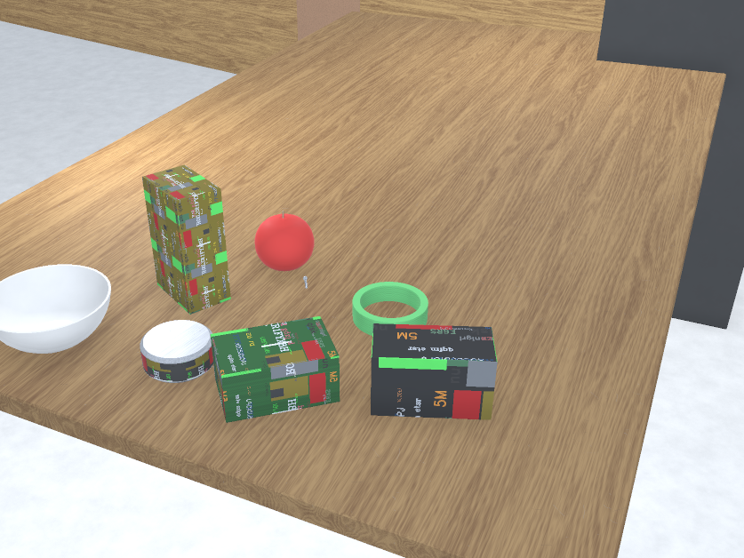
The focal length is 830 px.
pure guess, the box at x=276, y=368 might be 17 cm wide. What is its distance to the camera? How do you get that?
Real size: about 13.1 cm
Edges: (215, 378), (339, 358)
Size in the image = sqrt((339 - 215)^2 + (378 - 358)^2) = 126 px
Depth = focal length * real size / size in the image = 830 * 13.1 / 126 = 86.3 cm
